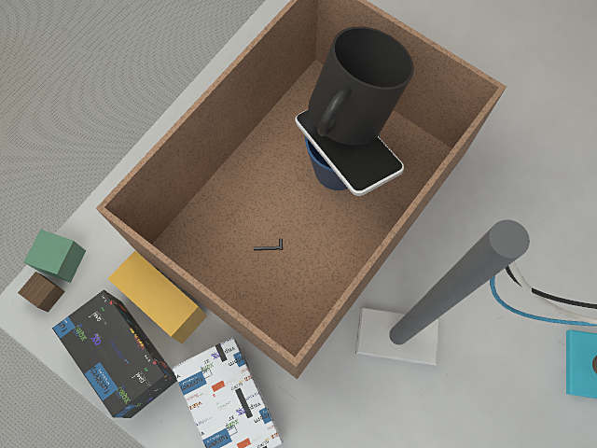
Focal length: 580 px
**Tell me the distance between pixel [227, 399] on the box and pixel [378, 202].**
32 cm

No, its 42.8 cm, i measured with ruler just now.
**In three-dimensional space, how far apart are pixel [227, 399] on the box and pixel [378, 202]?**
42.8 cm

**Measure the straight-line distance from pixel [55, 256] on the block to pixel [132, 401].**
27.9 cm

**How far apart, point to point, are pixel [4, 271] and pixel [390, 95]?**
196.8 cm

